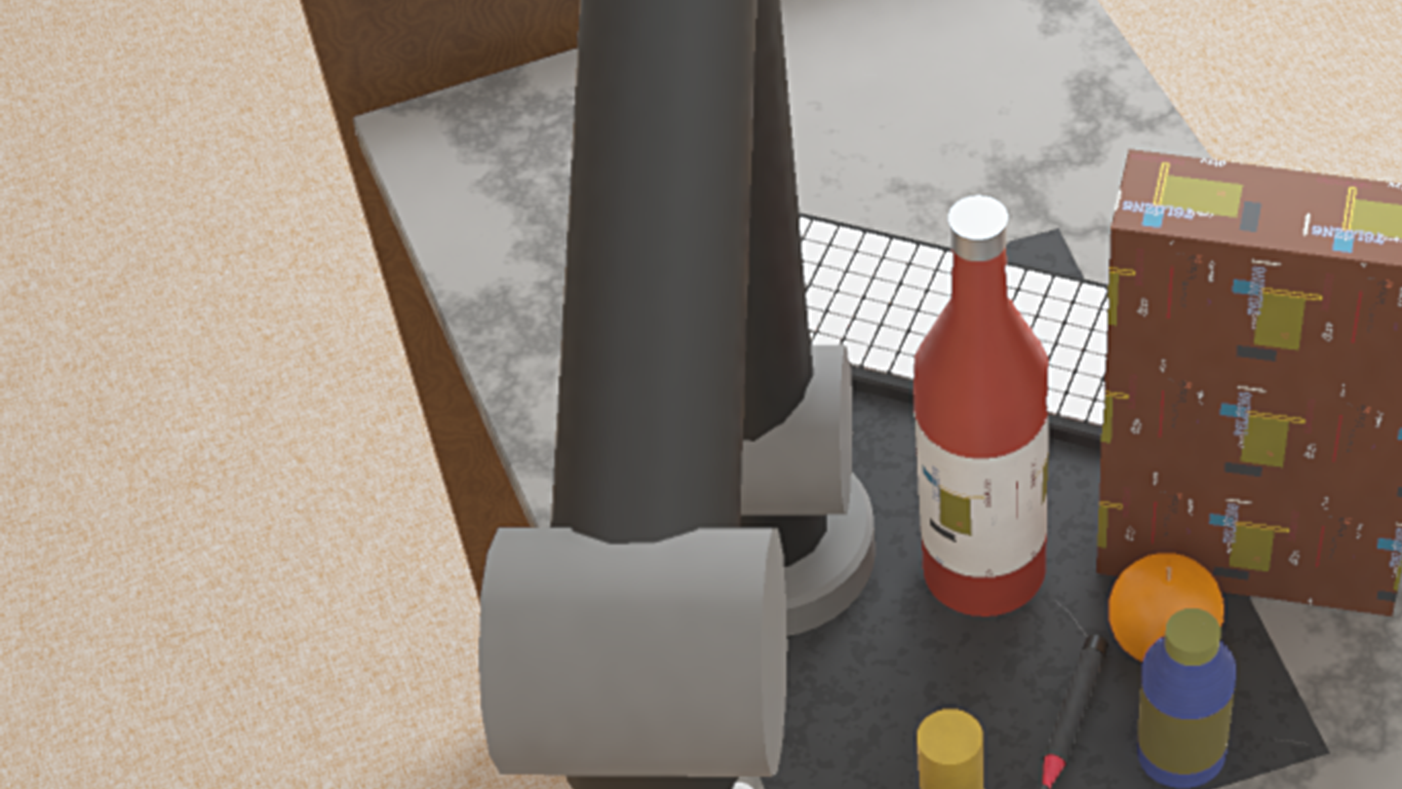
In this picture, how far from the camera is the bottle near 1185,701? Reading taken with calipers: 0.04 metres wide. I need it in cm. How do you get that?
Real span ≈ 4.0 cm, as given
Edges: (1142, 694), (1232, 701)
Span in pixels = sqrt((1232 - 1142)^2 + (701 - 694)^2) = 90 px
Focal length ≈ 2520 px
Distance from the camera = focal length * real span / span in pixels = 2520 * 4.0 / 90 = 112.0 cm
